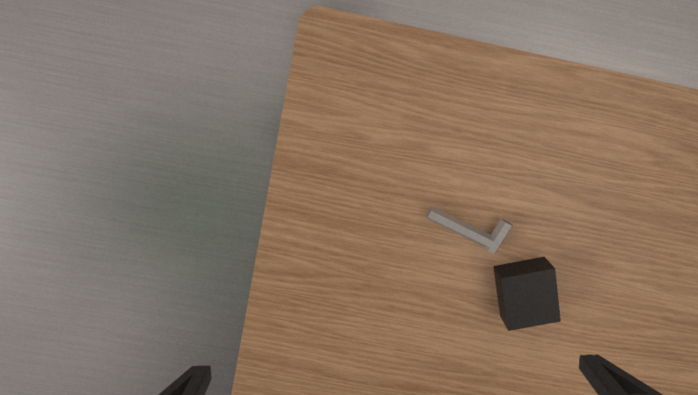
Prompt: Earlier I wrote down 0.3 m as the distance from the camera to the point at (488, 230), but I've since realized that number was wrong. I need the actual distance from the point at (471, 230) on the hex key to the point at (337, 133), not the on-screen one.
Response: The Euclidean distance from the point at (471, 230) on the hex key to the point at (337, 133) measures 0.099 m.

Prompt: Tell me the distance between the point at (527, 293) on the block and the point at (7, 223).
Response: The Euclidean distance from the point at (527, 293) on the block to the point at (7, 223) measures 0.319 m.

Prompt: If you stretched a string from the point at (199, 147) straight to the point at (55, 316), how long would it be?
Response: A straight line from the point at (199, 147) to the point at (55, 316) would be 0.149 m long.

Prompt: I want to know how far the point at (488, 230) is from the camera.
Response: The camera is separated from the point at (488, 230) by 0.351 m.

